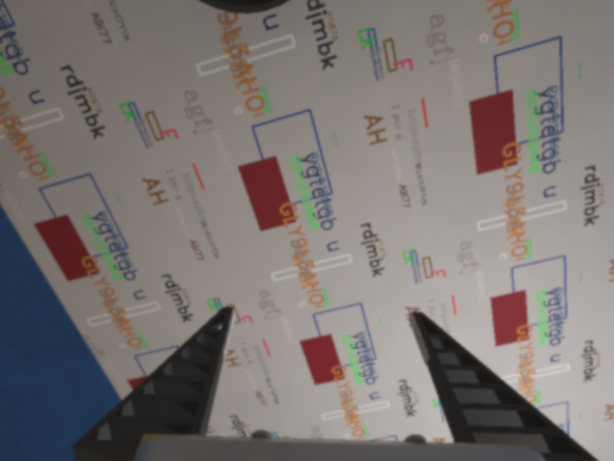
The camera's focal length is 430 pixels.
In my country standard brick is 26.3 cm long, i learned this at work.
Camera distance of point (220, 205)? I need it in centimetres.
35.6 cm

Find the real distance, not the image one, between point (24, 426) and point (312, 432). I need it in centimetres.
164.1 cm

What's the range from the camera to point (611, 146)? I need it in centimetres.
34.5 cm

